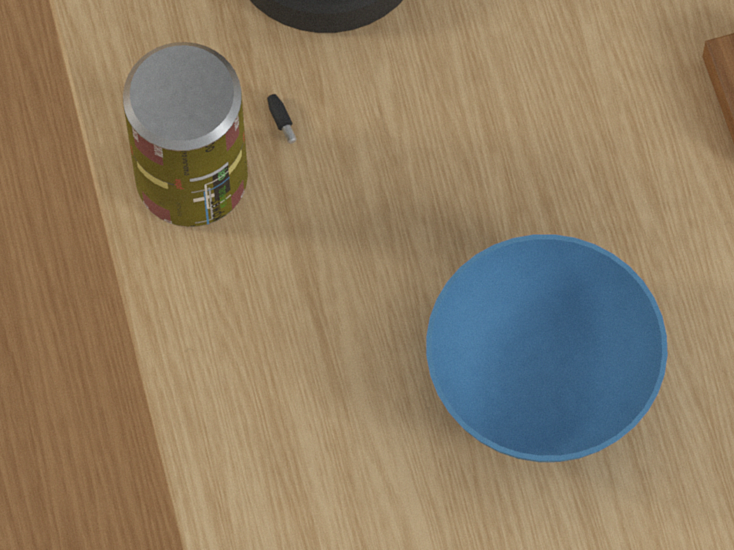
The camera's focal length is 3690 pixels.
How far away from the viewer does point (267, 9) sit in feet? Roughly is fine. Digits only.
7
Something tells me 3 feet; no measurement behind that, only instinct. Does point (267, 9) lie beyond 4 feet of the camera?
Yes
